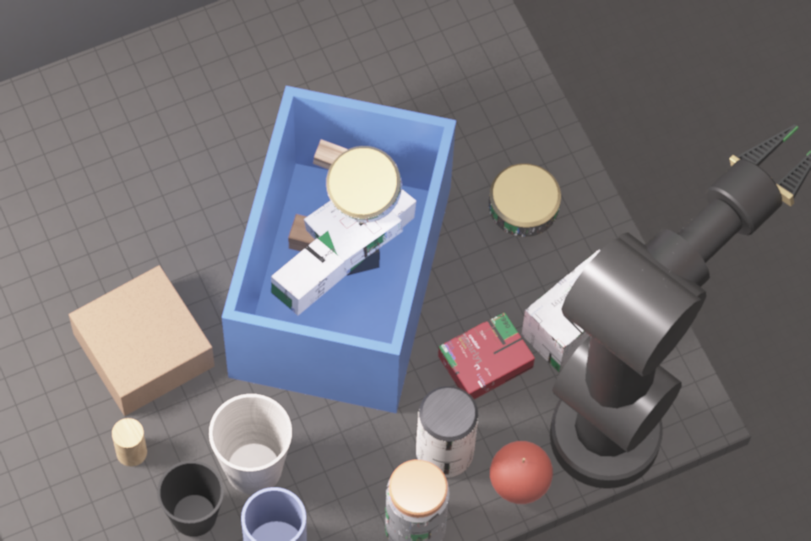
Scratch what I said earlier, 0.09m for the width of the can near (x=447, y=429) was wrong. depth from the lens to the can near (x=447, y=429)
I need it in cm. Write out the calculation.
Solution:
Actual span ≈ 6.4 cm
Opposite edges: (417, 427), (475, 435)
Span in the image = √((475 − 417)² + (435 − 427)²) = 59 px
Focal length ≈ 2530 px
Distance from the camera = focal length × actual span ÷ span in the image = 2530 × 6.4 ÷ 59 = 274.4 cm
